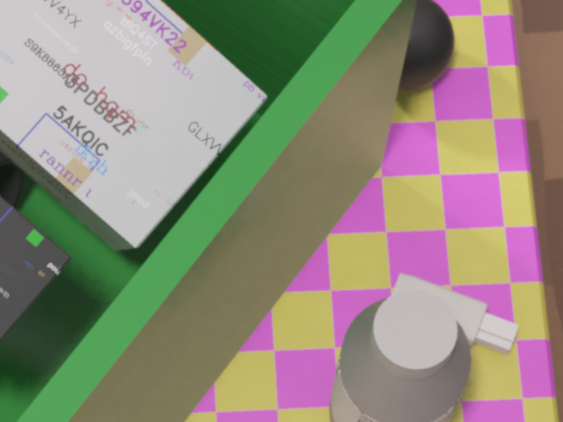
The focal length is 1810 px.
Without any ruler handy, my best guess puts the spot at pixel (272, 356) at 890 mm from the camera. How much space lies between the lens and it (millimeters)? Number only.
759
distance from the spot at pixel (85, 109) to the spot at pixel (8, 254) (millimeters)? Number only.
66
